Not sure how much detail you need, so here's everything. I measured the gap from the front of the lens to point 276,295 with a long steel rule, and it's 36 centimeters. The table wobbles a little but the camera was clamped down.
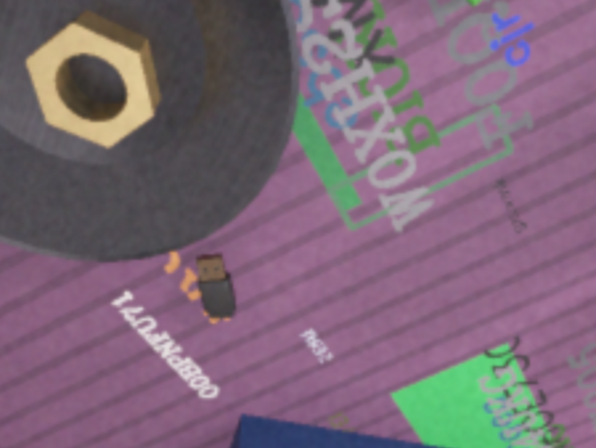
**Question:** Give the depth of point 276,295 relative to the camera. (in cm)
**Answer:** 36 centimeters

